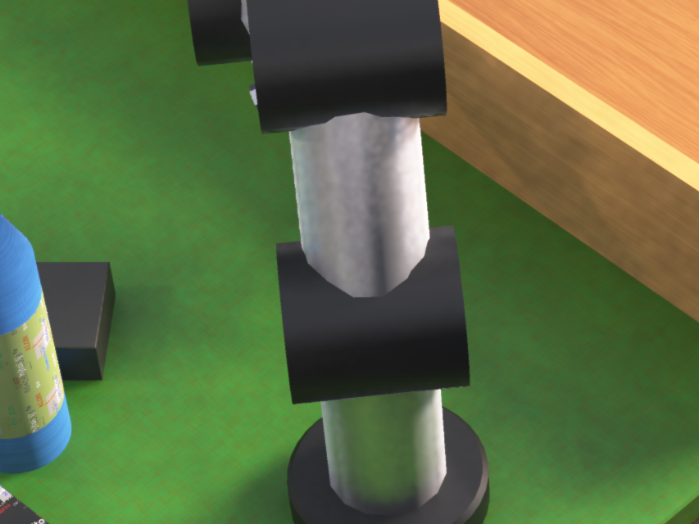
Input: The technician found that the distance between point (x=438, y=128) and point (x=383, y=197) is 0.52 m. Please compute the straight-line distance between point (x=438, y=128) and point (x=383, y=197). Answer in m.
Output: 0.52 m
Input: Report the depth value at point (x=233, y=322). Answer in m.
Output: 2.45 m
